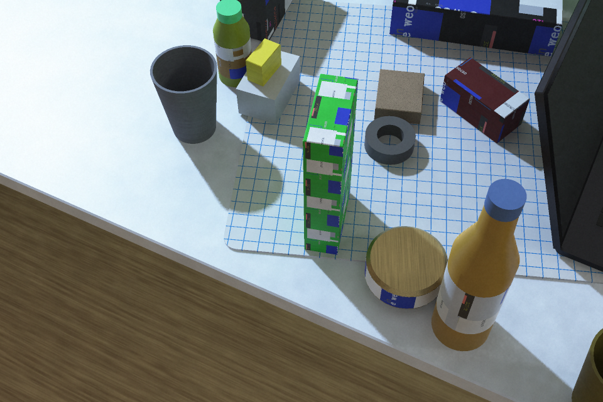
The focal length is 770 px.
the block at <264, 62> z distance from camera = 35.4 inches
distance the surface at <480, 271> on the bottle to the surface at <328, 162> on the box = 6.6 inches
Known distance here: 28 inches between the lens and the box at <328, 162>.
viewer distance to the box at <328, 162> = 28 inches
